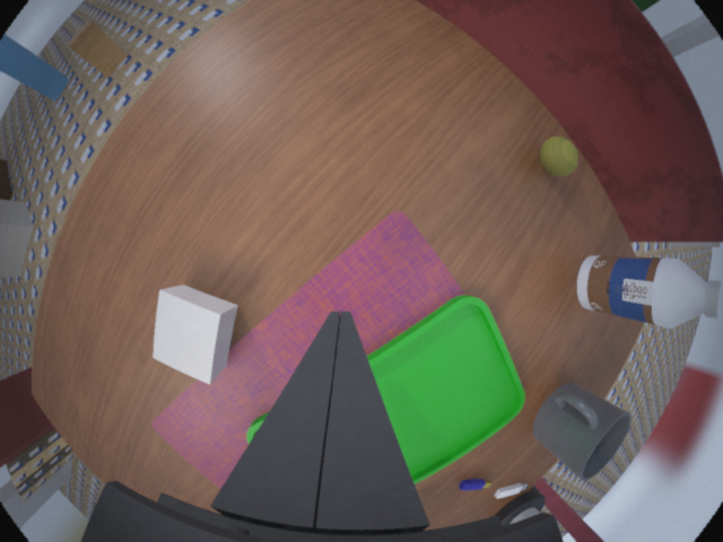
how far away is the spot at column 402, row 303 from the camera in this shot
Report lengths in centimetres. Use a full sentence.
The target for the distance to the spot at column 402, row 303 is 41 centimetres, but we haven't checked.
Seen from the camera, the spot at column 402, row 303 lies at a depth of 20.1 centimeters.

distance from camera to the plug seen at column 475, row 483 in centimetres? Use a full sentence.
The camera depth at the plug seen at column 475, row 483 is 21.5 centimeters.

